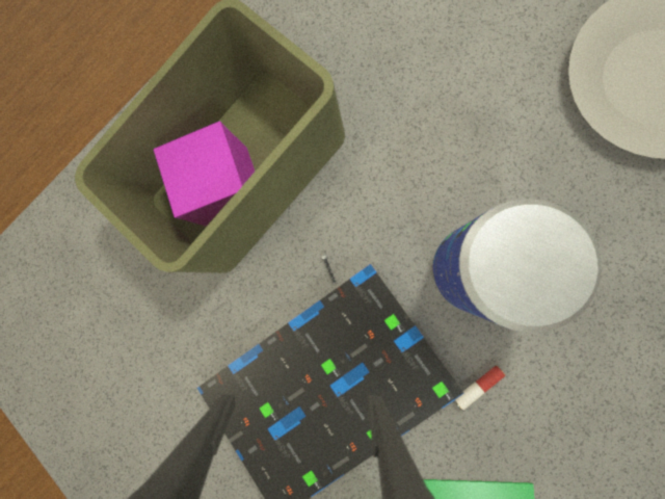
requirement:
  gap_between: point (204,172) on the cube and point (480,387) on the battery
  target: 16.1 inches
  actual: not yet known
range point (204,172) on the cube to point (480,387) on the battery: 10.8 inches
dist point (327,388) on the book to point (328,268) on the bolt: 3.9 inches
